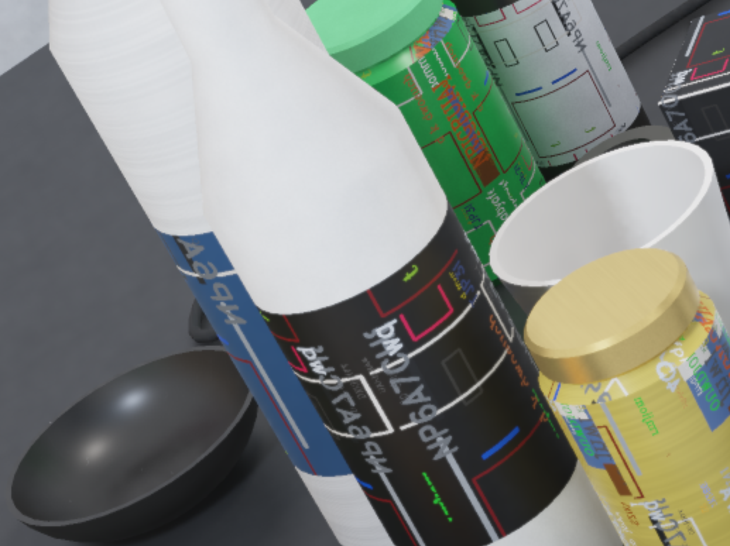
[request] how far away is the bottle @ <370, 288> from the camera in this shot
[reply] Approximately 1061 mm
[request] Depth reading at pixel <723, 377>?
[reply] Approximately 1049 mm
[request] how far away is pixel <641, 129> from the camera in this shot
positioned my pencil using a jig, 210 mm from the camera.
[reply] Approximately 1377 mm
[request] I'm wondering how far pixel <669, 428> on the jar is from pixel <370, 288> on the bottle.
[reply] Approximately 111 mm
